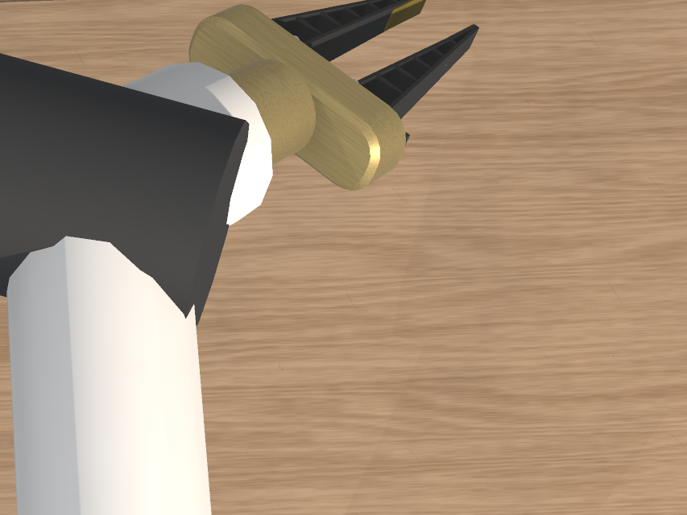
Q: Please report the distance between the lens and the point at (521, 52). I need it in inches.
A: 51.3 inches
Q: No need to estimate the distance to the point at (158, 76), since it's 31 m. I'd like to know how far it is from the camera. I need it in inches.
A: About 31.2 inches, going by the photo. Is 31 m a typo?
